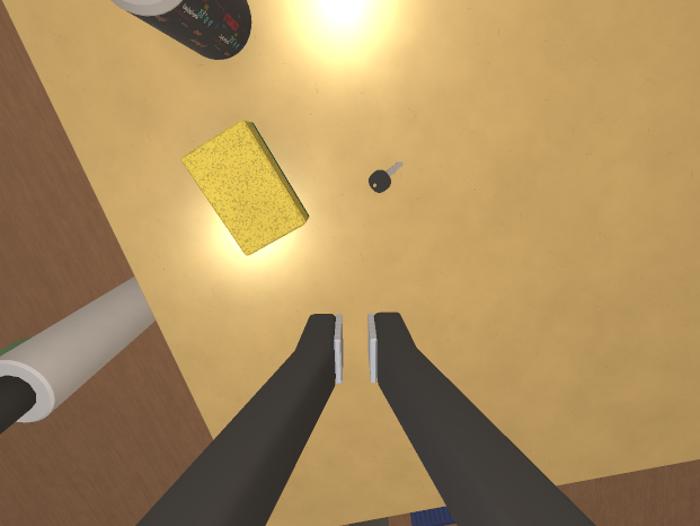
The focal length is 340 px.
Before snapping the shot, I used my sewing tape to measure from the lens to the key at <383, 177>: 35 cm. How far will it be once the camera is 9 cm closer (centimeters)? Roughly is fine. 26 cm
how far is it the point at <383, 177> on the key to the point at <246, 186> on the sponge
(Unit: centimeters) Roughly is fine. 14 cm
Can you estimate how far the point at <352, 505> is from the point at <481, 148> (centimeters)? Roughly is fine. 51 cm
